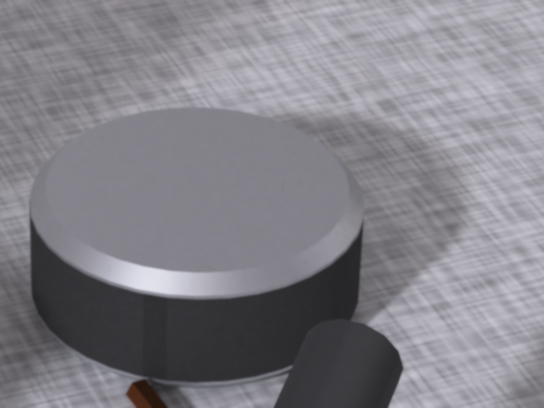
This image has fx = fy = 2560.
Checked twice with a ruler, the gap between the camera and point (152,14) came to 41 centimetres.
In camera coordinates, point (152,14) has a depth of 41 centimetres.
